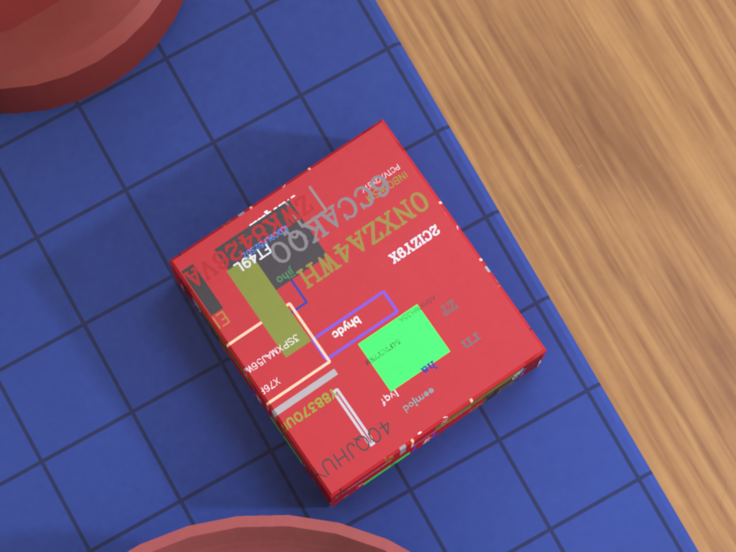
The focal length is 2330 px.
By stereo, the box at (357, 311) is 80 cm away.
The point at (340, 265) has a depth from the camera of 80 cm.
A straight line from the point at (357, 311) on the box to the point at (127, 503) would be 11 cm long.
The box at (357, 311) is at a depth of 80 cm.
